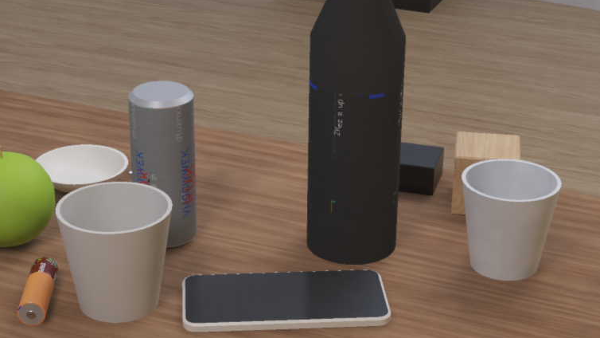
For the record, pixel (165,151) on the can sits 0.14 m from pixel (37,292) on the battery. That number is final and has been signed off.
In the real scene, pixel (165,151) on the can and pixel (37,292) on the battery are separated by 0.14 m, point to point.
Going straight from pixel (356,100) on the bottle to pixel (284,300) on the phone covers 0.149 m.
